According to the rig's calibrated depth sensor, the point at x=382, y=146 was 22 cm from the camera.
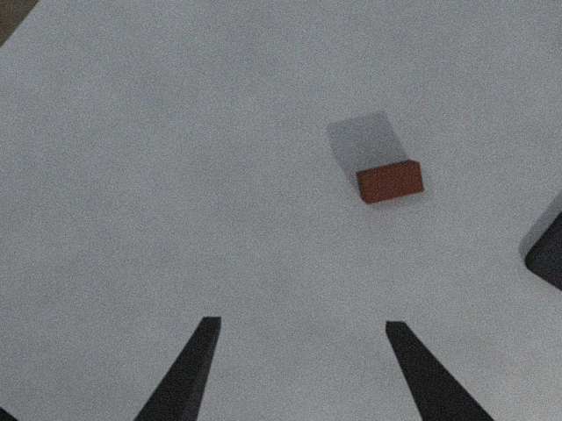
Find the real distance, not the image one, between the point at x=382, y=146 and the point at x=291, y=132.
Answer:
5.5 cm
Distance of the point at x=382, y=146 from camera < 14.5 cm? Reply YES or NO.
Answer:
NO
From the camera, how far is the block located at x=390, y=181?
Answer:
20.8 cm
